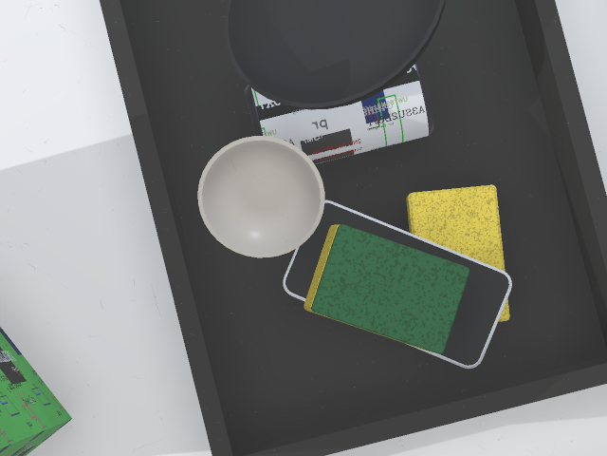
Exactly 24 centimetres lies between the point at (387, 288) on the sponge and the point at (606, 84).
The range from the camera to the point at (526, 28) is 114 centimetres.
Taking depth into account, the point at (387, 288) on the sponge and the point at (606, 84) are 24 centimetres apart.
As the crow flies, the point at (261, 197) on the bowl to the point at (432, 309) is 14 centimetres.
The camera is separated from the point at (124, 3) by 113 centimetres.
